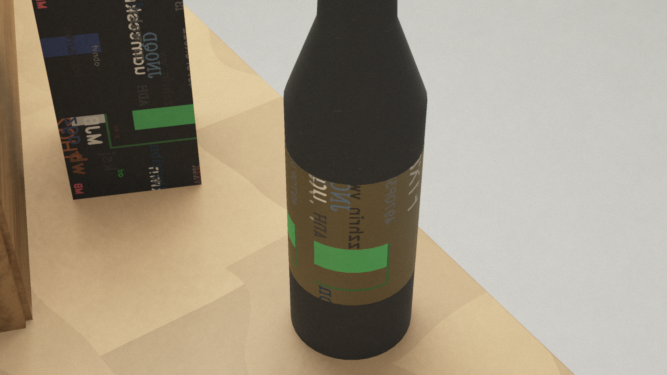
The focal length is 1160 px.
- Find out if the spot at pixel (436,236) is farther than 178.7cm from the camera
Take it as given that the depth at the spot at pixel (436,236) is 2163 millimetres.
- yes
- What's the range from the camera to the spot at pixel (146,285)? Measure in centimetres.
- approximately 82.5cm
